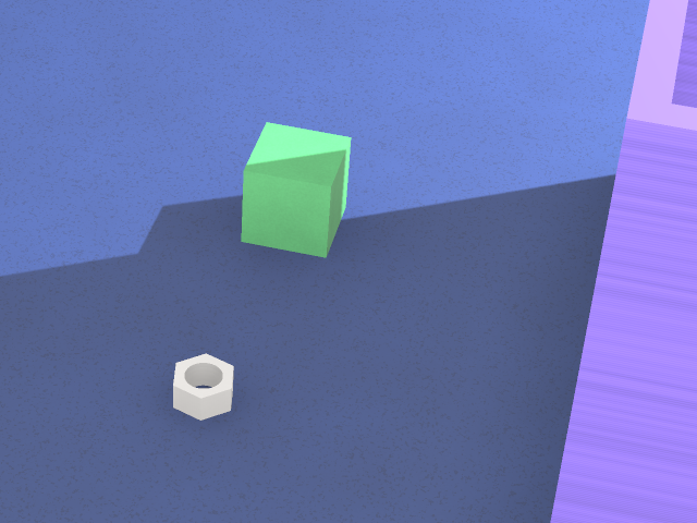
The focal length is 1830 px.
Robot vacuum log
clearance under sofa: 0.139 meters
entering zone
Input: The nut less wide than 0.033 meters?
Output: yes
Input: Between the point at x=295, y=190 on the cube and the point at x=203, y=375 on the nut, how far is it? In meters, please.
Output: 0.084
